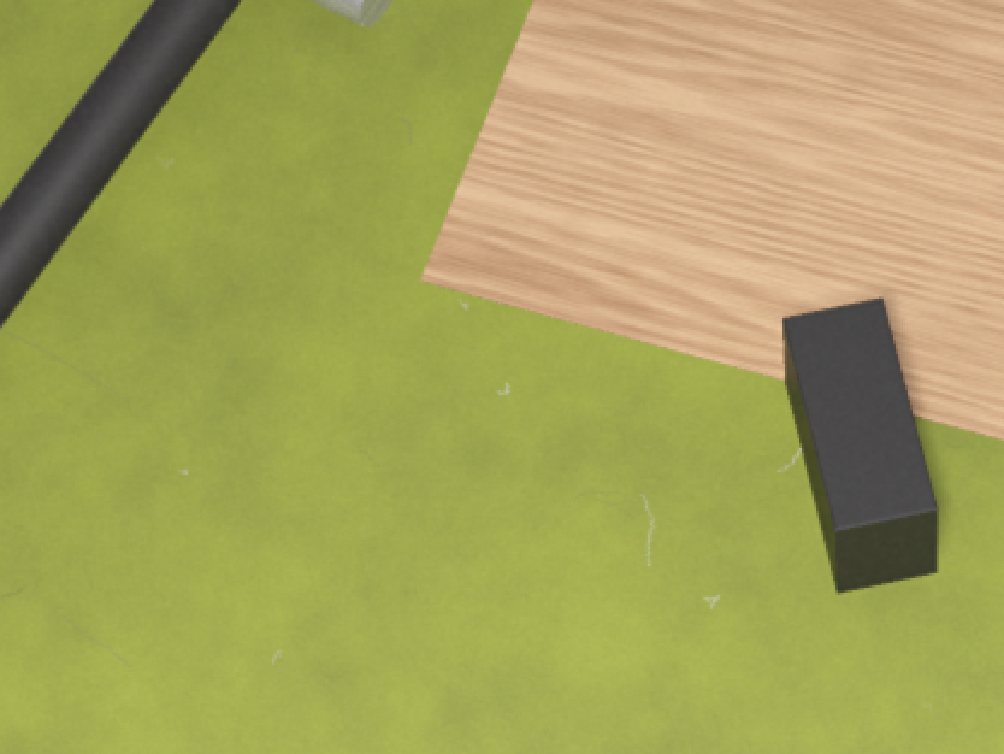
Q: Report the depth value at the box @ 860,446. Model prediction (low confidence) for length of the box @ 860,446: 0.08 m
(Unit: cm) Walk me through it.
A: Physical size ≈ 9.2 cm
Opposite edges: (827, 309), (894, 580)
Size in pixels = sqrt((894 - 827)^2 + (580 - 309)^2) = 279 px
Focal length ≈ 4550 px
Distance = focal length * physical size / size in pixels = 4550 * 9.2 / 279 = 150.0 cm
